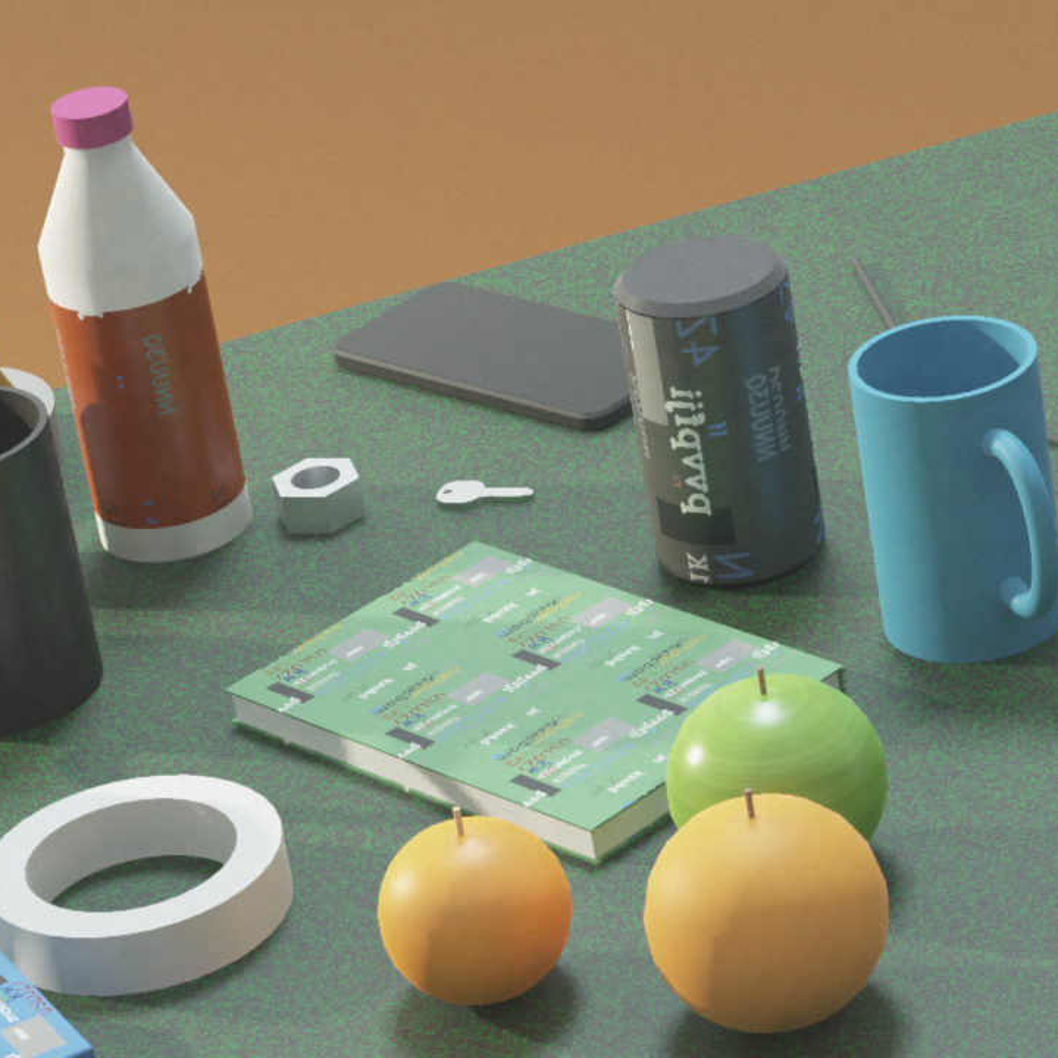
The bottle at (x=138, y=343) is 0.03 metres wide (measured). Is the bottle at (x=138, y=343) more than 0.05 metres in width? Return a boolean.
false
